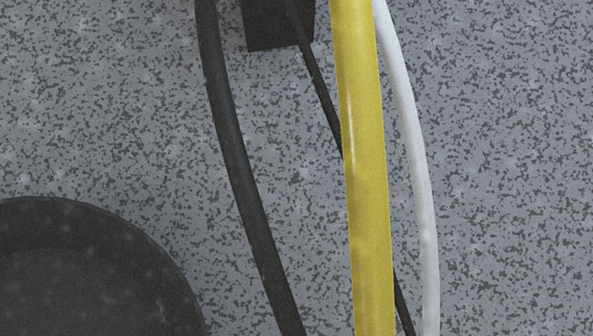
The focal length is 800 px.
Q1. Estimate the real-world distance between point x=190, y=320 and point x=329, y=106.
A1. approximately 0.247 metres

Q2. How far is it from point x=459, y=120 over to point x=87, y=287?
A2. approximately 0.291 metres

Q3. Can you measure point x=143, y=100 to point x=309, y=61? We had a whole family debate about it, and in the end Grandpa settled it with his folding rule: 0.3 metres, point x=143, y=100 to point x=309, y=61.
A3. 0.3 metres

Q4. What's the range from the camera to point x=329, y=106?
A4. approximately 0.306 metres

